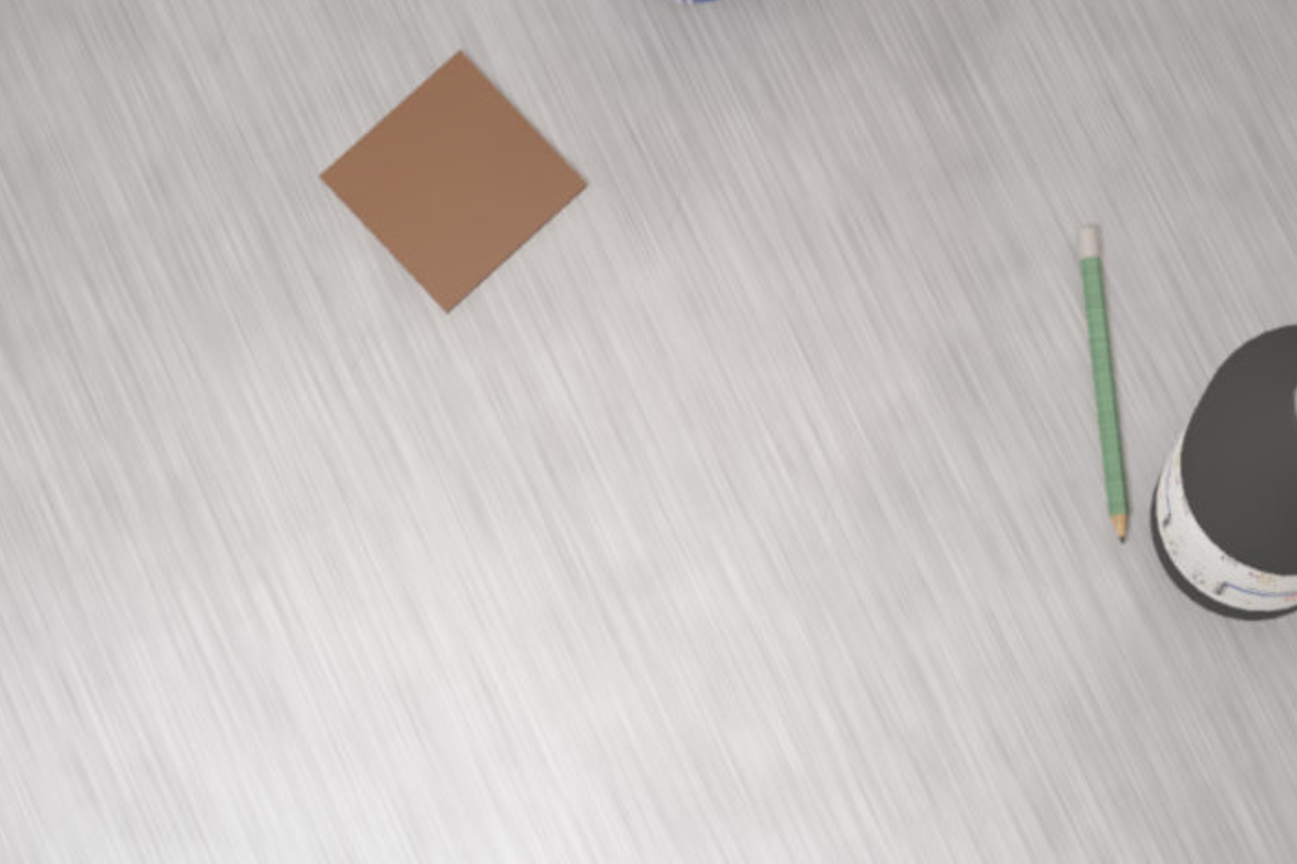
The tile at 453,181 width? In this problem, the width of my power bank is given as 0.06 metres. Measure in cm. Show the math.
Depth ≈ 187.8 cm
Edge pixels: (384, 243), (524, 117)
Size in the image = √((524 - 384)² + (243 - 117)²) = 188 px
Focal length ≈ 4240 px
Physical size = depth × size in the image / focal length = 187.8 × 188 / 4240 = 8.3 cm
